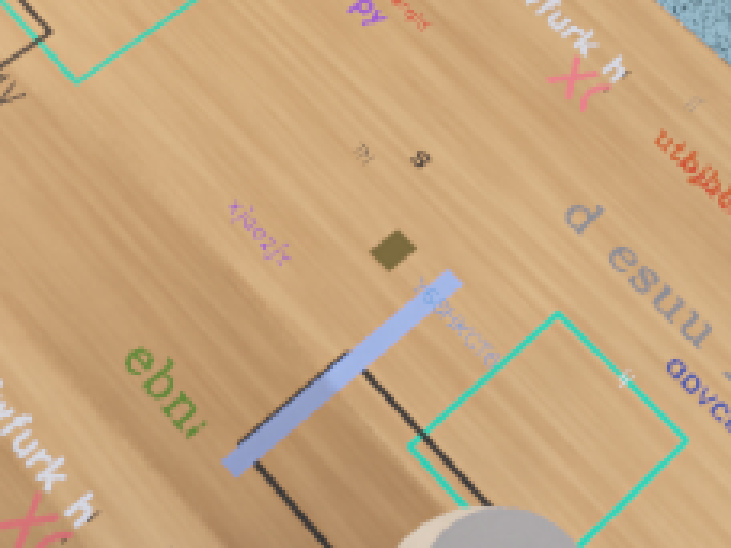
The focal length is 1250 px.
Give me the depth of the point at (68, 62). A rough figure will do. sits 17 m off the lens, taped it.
Roughly 17 inches. The 17 m figure must have the wrong number or unit.

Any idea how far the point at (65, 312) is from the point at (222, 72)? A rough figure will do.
approximately 4 inches

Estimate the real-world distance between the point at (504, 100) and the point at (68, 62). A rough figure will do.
approximately 6 inches

